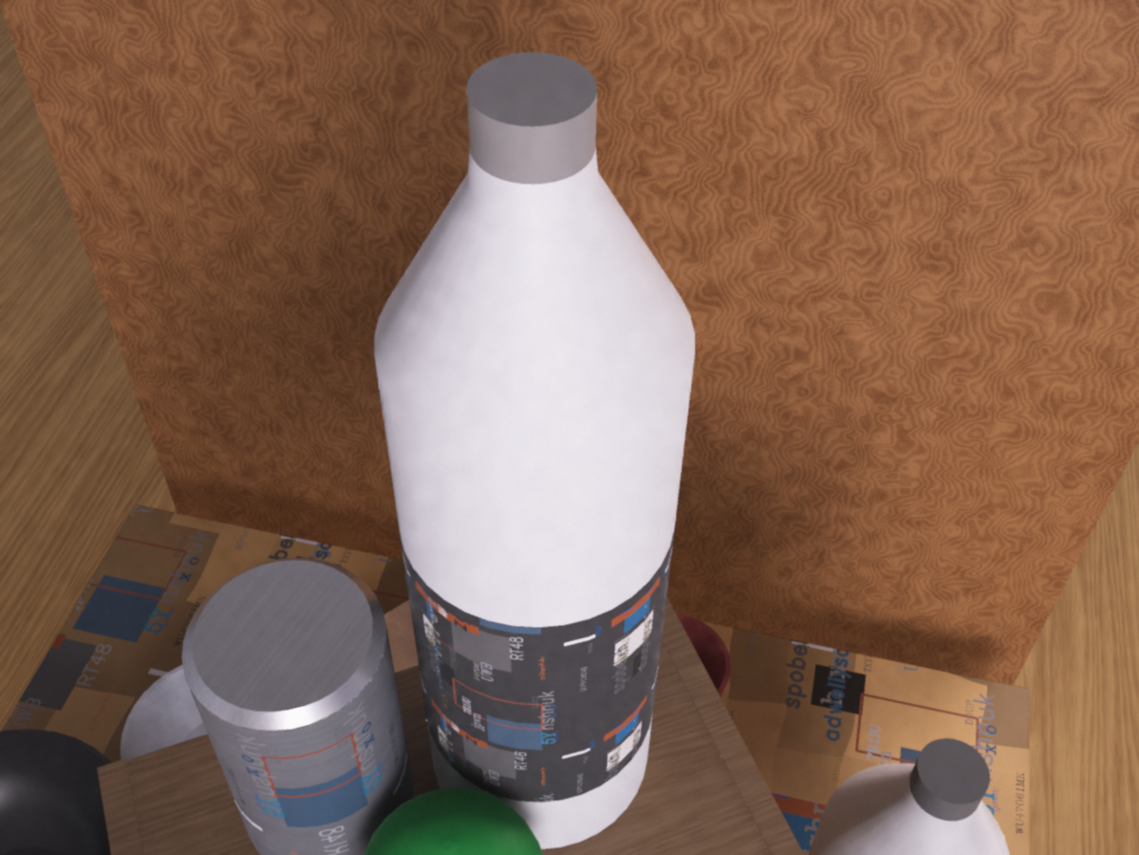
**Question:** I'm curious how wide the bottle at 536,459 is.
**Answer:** 8.4cm.

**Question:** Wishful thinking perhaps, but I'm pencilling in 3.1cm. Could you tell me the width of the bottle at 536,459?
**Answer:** 8.4cm.

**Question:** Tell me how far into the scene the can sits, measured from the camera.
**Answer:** 40.1cm.

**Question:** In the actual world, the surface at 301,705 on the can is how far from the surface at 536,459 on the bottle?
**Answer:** 13.2cm.

